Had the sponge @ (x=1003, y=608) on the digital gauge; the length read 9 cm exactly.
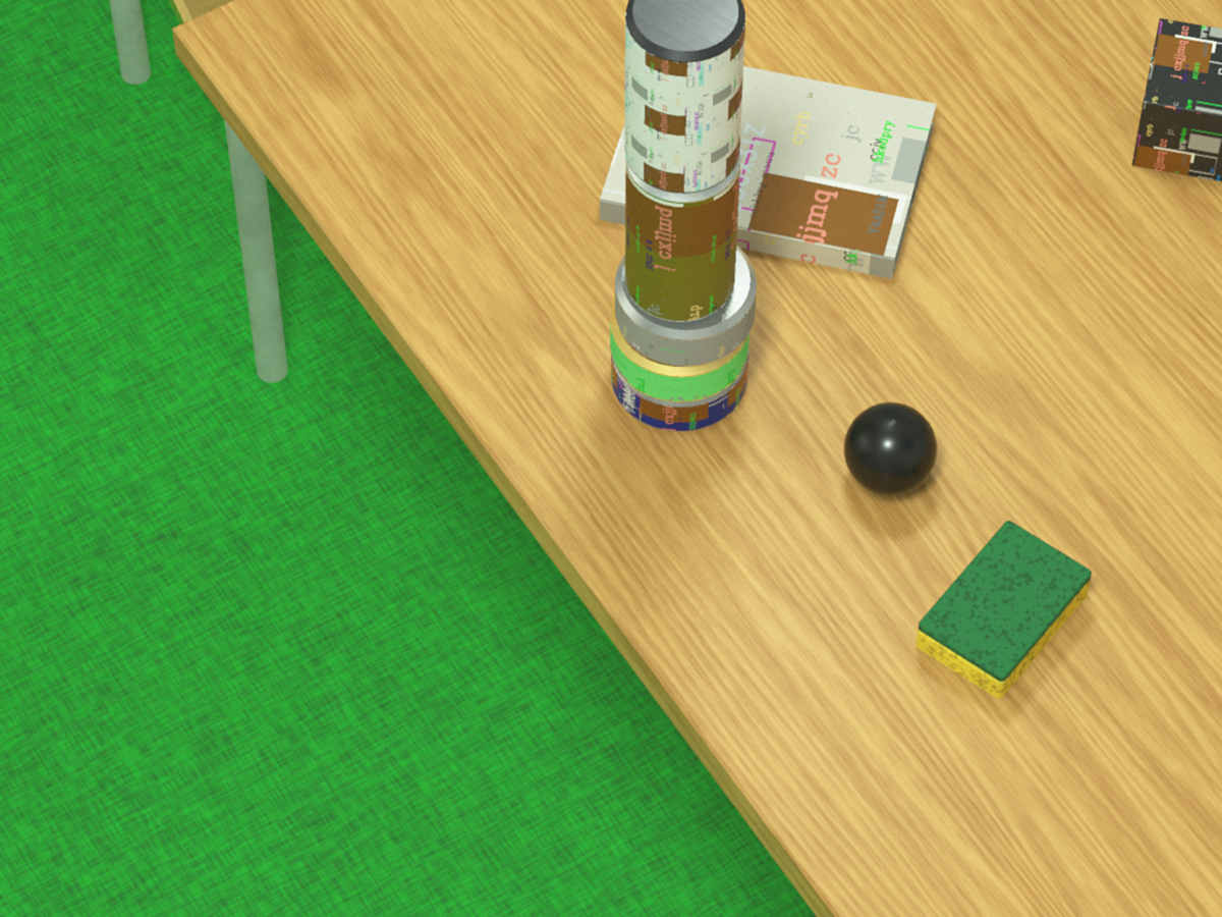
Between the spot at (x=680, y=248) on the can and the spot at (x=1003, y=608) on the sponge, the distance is 26 cm.
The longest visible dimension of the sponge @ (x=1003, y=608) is 9 cm.
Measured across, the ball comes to 5 cm.
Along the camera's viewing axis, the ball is 208 cm out.
